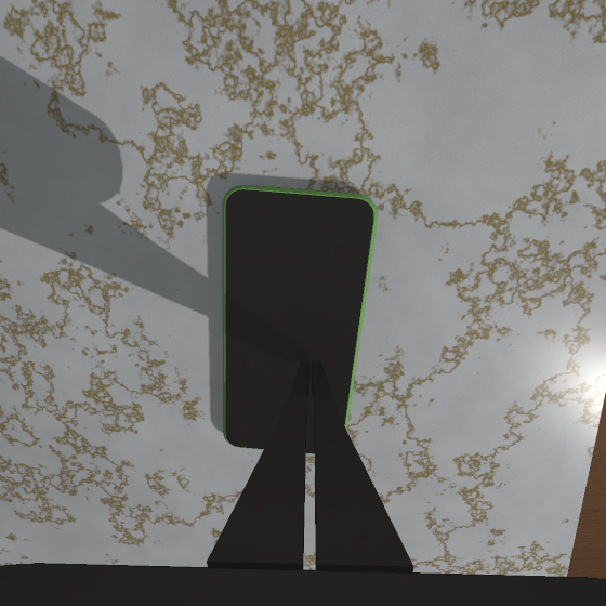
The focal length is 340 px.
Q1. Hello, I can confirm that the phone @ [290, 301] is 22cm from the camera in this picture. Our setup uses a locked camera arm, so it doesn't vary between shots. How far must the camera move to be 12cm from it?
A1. 10cm.

